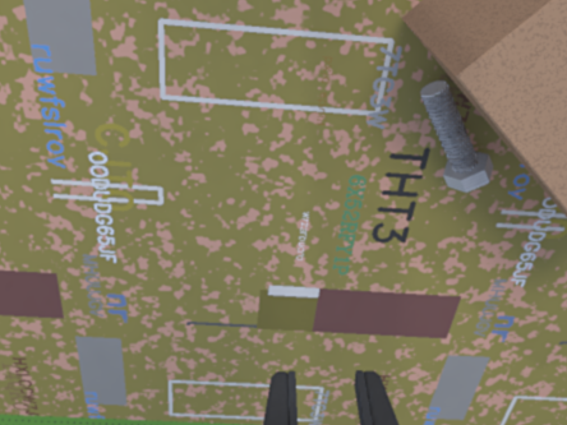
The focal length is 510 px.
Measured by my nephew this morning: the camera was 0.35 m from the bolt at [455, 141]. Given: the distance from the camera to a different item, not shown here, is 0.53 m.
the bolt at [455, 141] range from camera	0.35 m
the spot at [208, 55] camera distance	0.33 m
